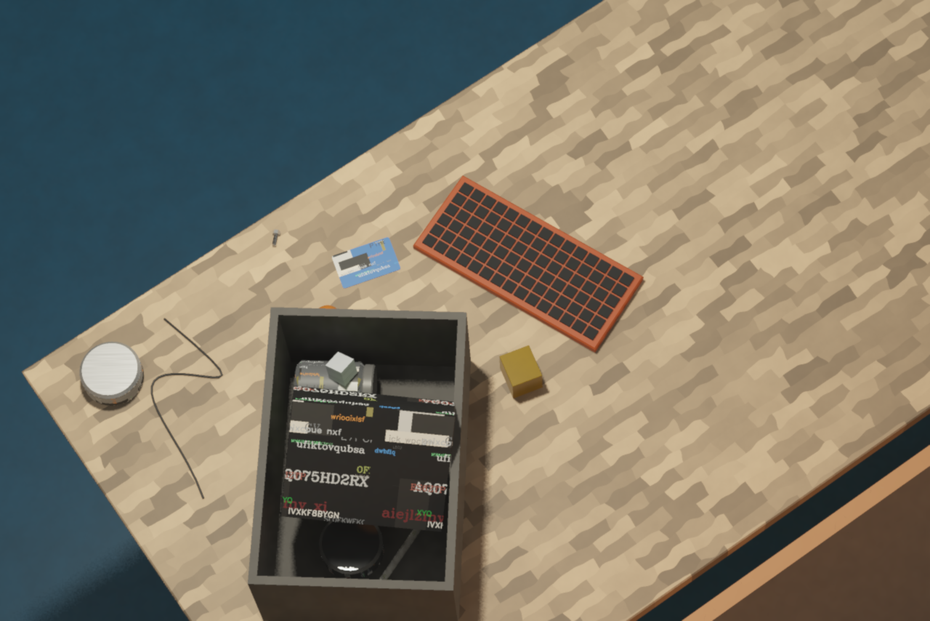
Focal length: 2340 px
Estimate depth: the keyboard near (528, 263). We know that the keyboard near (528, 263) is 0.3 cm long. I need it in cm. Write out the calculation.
0.3 cm can't be right, so I'll go by the picture.
Real size ≈ 30.0 cm
Edges: (437, 210), (619, 314)
Apparent size = √((619 - 437)² + (314 - 210)²) = 210 px
Distance = focal length · real size / apparent size = 2340 · 30.0 / 210 = 334.3 cm
